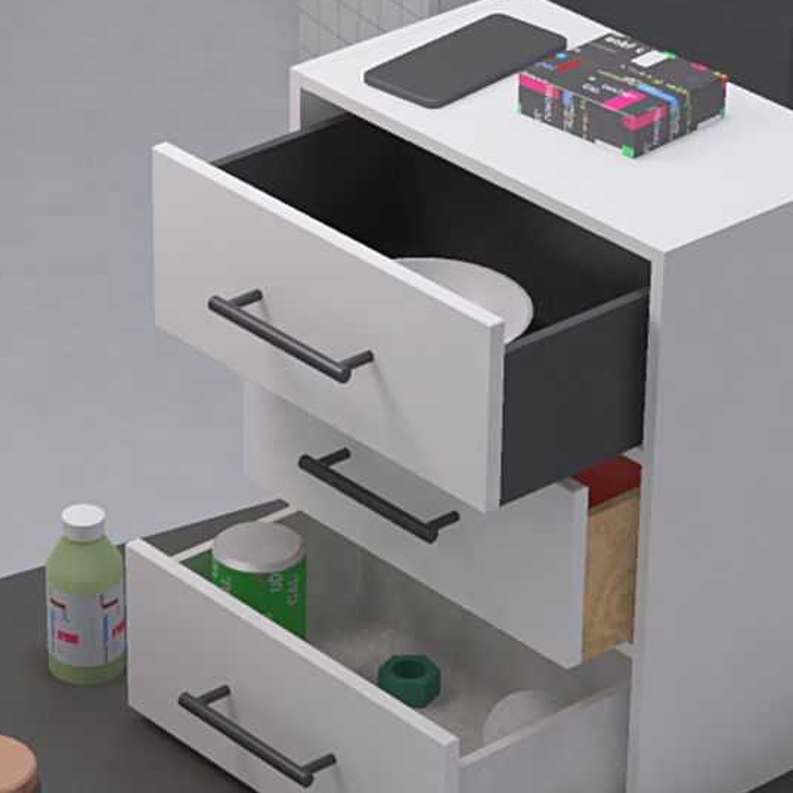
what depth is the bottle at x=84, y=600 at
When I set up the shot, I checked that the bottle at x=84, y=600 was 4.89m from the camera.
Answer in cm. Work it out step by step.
Depth = 489.0 cm (from the question)
Answer: 489.0 cm
